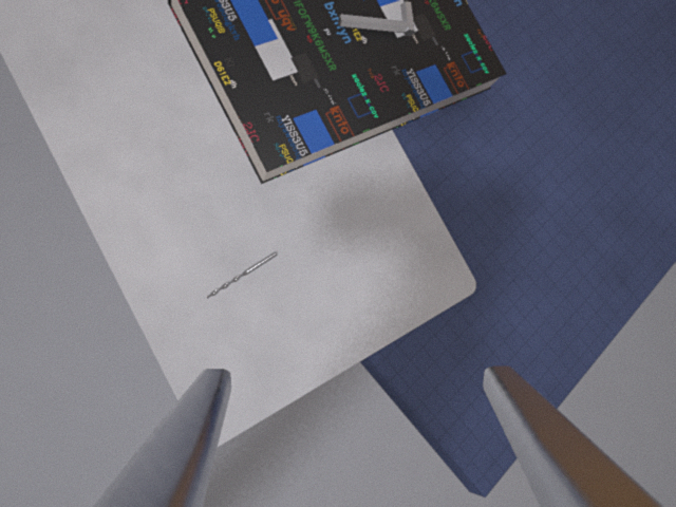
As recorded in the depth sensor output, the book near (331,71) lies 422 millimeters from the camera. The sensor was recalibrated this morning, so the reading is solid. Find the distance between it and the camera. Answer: 422 millimeters
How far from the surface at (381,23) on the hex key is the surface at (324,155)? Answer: Approximately 113 millimeters
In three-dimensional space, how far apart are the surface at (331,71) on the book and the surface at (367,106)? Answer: Approximately 38 millimeters
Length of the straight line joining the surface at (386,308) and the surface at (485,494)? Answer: Approximately 156 millimeters
